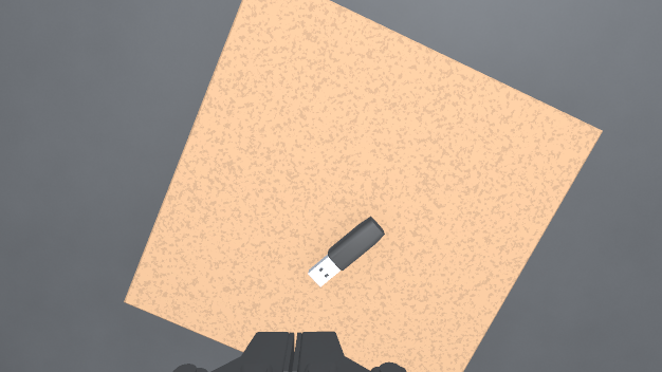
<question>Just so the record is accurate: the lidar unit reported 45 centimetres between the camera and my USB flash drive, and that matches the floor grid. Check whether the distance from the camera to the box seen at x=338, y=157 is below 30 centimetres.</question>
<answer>yes</answer>
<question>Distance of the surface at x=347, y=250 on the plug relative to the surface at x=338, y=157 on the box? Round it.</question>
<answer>roughly 4 centimetres</answer>
